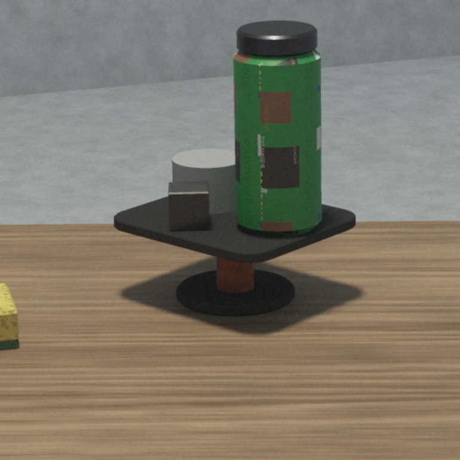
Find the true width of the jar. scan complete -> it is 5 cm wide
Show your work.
True size = 5.0 cm (as stated)
Answer: 5.0 cm
